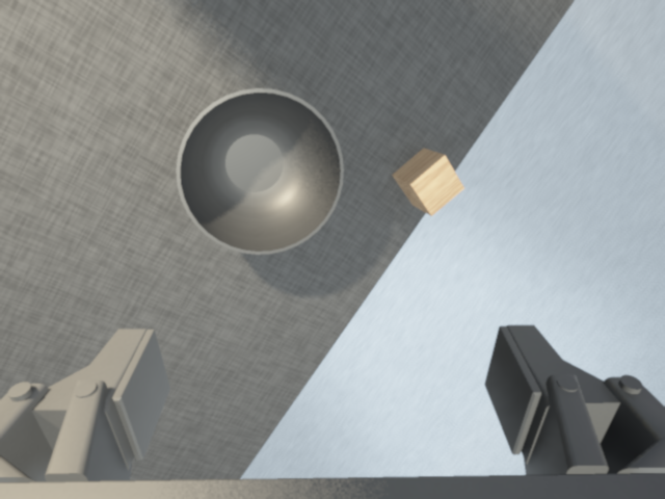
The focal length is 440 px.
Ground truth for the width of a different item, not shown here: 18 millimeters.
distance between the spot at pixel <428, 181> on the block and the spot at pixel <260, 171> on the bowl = 172 millimeters
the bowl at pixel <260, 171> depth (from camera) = 441 millimeters
